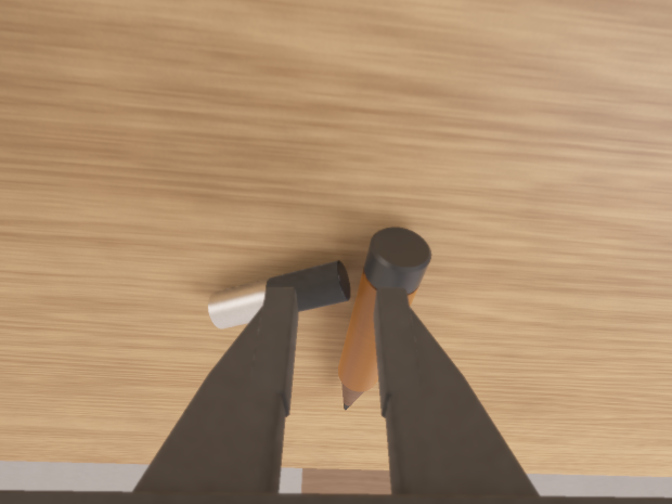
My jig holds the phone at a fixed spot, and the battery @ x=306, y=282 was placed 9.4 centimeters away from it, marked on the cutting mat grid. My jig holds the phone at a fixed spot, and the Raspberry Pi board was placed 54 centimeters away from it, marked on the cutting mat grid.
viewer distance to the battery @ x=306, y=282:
9.4 centimeters
